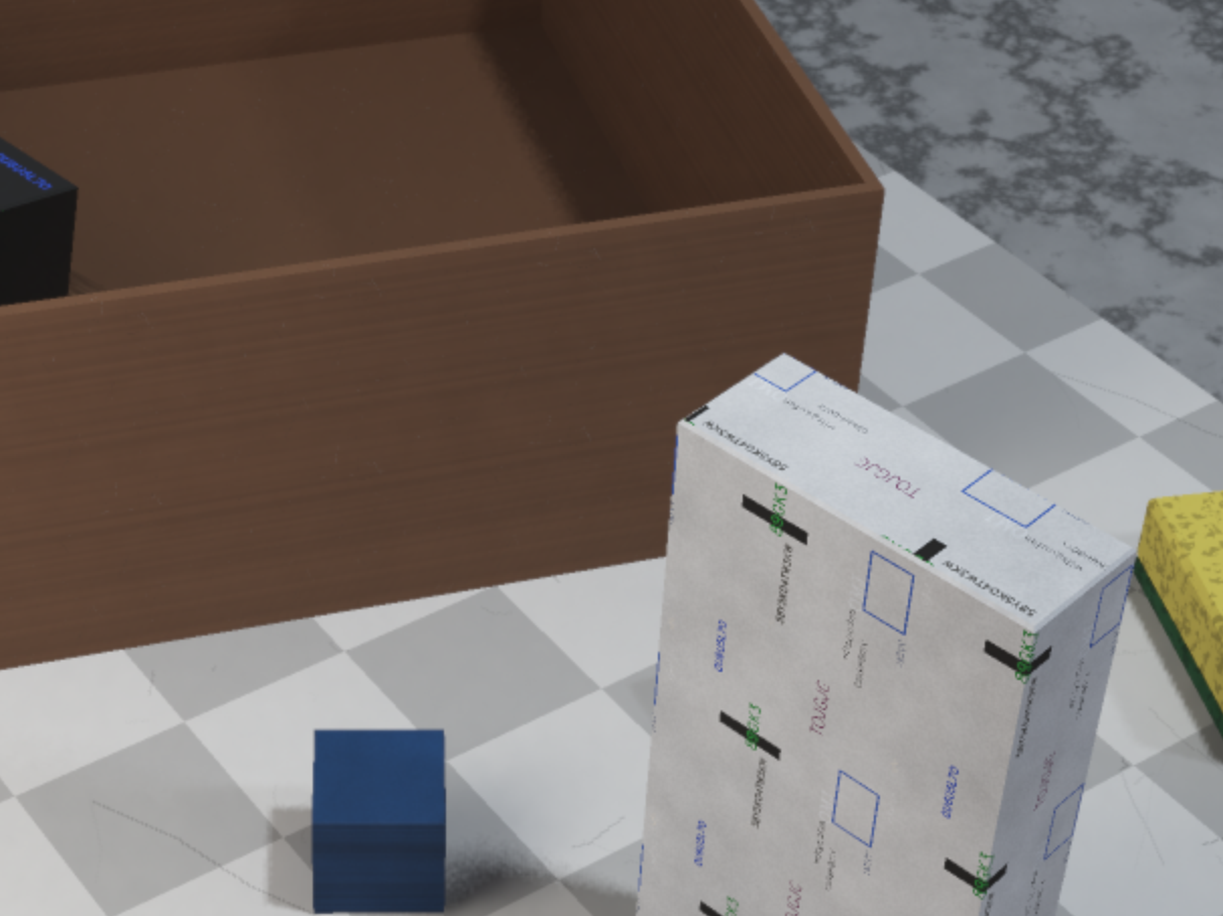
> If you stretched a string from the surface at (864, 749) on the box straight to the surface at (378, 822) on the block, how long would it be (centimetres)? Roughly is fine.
About 15 centimetres, straight-line.
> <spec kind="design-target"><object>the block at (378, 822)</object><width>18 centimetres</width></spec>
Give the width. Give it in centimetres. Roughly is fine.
Somewhere near 3 centimetres.
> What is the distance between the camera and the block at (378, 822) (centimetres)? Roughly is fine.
Approximately 71 centimetres.
